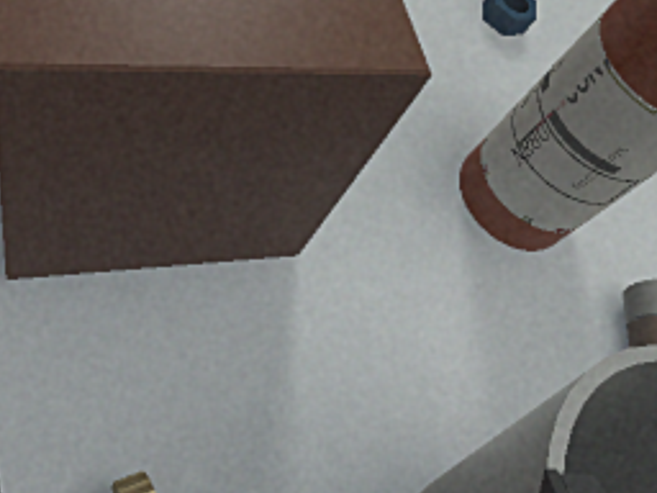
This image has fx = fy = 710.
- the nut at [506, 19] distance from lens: 28.8 centimetres
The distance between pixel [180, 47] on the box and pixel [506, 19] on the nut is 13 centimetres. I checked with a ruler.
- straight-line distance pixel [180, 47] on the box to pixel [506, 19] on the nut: 13 centimetres
